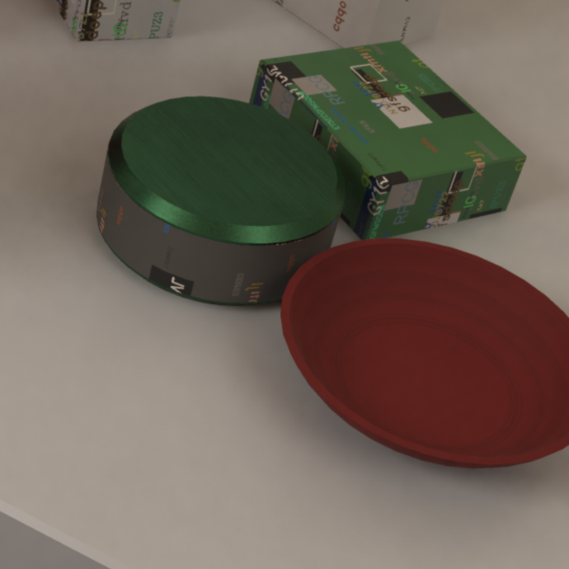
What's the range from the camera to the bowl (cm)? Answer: approx. 51.3 centimetres
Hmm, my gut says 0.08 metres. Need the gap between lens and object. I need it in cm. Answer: approx. 51.3 centimetres
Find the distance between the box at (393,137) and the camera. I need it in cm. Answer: approx. 57.3 centimetres
